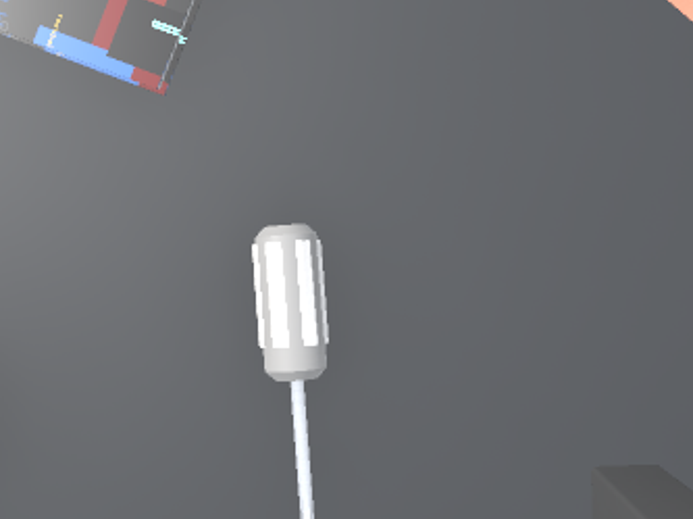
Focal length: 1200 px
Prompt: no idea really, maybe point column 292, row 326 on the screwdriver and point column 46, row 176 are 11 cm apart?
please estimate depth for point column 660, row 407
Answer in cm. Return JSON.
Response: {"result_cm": 36.8}

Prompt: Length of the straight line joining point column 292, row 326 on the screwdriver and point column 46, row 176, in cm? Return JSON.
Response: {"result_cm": 9.3}

